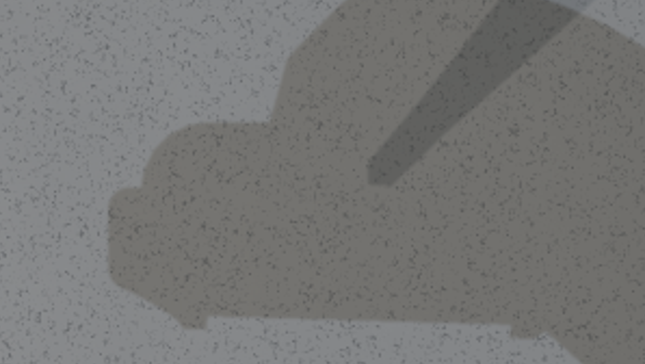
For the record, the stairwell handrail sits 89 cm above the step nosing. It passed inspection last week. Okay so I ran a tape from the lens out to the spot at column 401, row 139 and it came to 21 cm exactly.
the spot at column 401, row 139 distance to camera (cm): 21
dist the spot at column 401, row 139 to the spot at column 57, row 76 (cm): 11.2
